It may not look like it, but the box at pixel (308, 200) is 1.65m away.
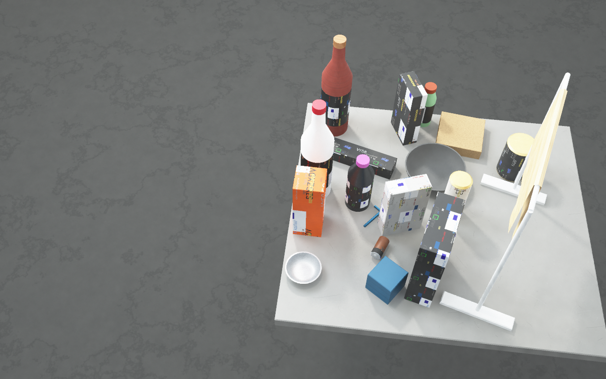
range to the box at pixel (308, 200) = 1.65m.
